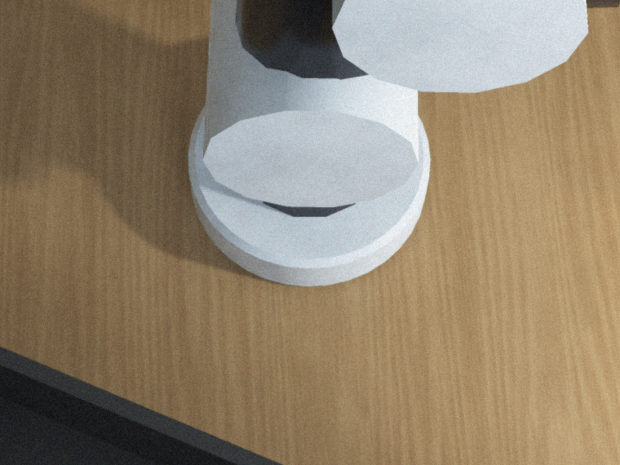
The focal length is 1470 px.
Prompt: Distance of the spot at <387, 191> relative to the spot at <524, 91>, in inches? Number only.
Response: 7.5

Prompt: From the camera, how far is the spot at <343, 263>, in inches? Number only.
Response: 32.8

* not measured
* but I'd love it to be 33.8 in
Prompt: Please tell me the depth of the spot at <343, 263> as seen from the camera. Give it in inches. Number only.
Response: 32.8

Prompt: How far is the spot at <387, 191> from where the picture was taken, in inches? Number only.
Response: 30.2

